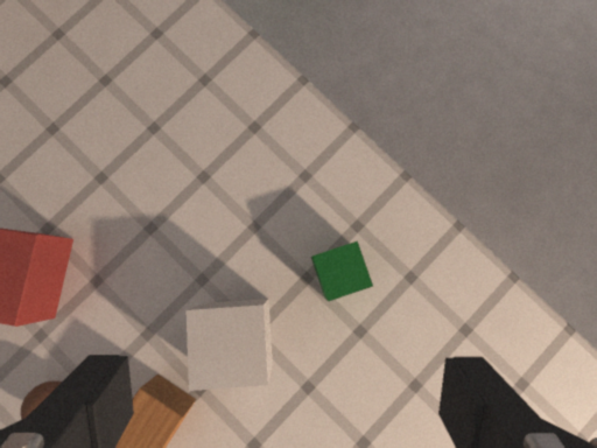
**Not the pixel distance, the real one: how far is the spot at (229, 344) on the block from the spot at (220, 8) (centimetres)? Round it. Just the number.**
24

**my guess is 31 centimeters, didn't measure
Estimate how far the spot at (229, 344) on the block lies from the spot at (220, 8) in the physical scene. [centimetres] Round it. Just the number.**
24

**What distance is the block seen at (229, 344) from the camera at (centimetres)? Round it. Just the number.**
22

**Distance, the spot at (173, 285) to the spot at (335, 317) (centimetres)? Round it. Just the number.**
11

